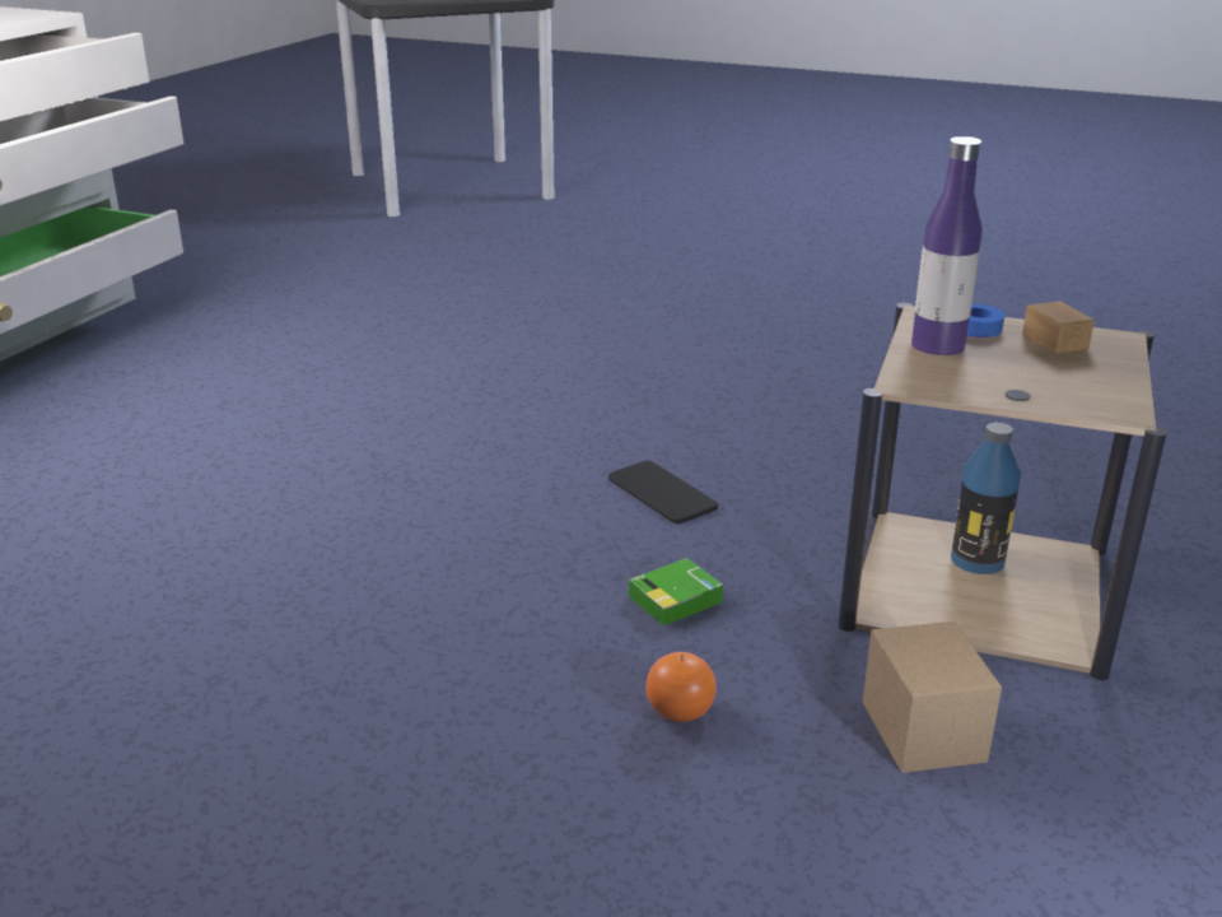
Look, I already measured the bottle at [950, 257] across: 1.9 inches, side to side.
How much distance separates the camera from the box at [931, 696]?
38.8 inches.
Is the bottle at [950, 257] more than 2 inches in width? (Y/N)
N.
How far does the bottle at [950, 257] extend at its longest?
7.8 inches.
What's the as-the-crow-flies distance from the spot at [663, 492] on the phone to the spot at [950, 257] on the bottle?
17.7 inches.
